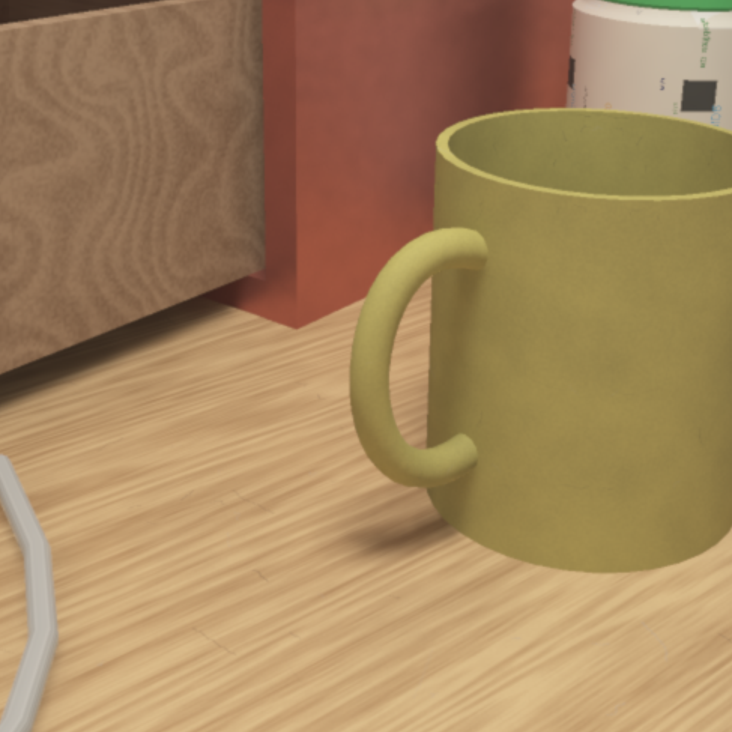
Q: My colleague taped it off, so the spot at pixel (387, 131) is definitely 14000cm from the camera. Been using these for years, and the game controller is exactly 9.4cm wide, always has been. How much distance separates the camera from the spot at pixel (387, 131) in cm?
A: Roughly 48.8cm. The 14000cm figure must have the wrong number or unit.
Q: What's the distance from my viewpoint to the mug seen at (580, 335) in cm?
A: 31cm.
